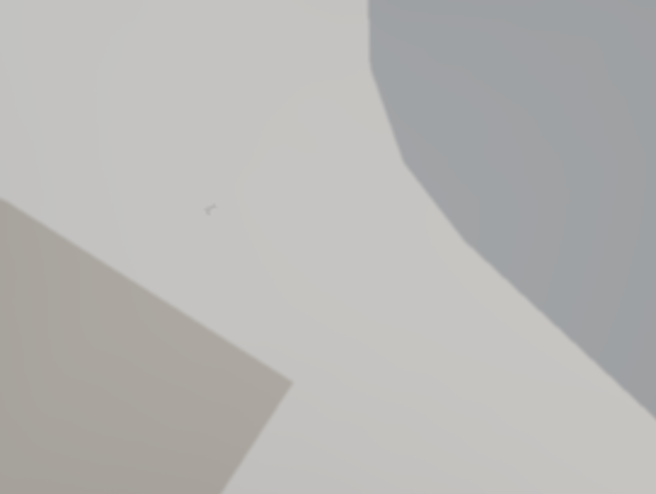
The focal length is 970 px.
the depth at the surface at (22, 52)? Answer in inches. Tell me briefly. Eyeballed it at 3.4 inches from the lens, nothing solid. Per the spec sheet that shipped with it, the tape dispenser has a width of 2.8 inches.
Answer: That's 5.1 inches.
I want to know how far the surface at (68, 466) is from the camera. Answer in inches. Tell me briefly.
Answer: About 5.1 inches.
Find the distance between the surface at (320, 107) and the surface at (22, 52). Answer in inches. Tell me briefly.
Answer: I get 1.6 inches.
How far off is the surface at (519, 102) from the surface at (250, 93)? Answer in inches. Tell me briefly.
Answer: Roughly 1.4 inches in a straight line.
